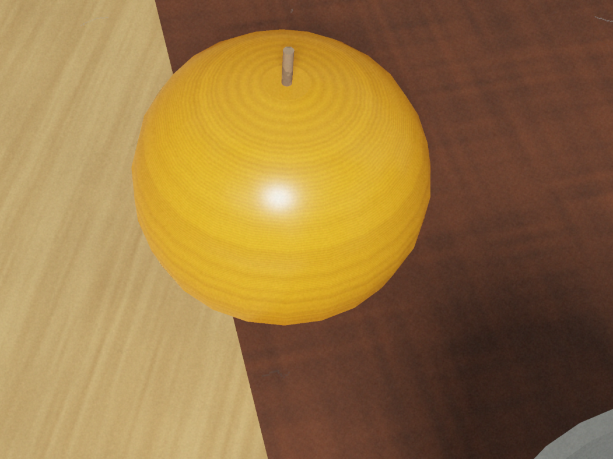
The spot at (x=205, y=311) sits 26.1cm from the camera.
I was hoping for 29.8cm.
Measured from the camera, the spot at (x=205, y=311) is 26.1cm away.
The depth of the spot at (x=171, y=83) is 22.8cm.
